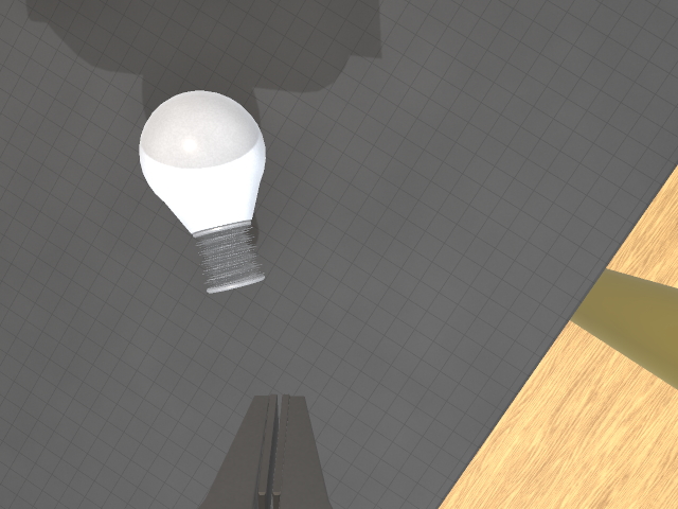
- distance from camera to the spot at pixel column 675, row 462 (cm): 95
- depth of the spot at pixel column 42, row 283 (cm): 28
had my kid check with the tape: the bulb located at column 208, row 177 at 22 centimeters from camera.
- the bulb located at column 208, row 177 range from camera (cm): 22
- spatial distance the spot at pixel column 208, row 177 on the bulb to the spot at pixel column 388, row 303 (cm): 10
